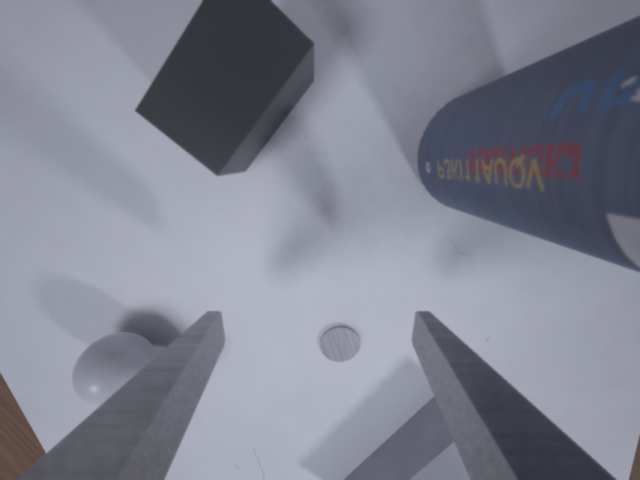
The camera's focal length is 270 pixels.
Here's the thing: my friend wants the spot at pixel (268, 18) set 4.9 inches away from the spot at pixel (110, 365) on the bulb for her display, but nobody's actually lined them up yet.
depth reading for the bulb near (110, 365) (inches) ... 5
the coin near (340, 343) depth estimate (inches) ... 6.2
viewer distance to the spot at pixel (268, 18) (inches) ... 3.2
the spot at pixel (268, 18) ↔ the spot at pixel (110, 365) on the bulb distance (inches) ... 6.1
